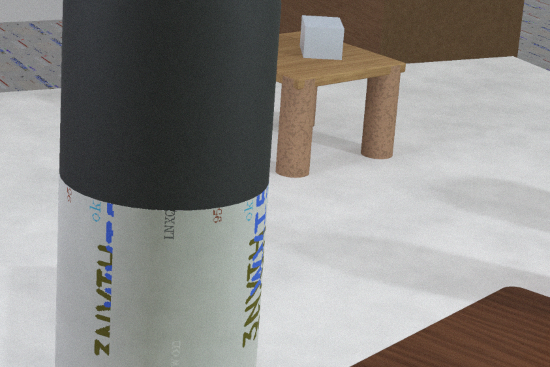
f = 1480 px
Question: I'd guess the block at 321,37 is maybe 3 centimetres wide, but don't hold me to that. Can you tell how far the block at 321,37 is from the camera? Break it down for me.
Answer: Physical span ~ 3.3 cm
Edges: (300, 36), (342, 38)
Apparent span = sqrt((342 - 300)**2 + (38 - 36)**2) = 42 px
Depth = focal length * physical span / apparent span = 1480 * 3.3 / 42 = 116.3 cm
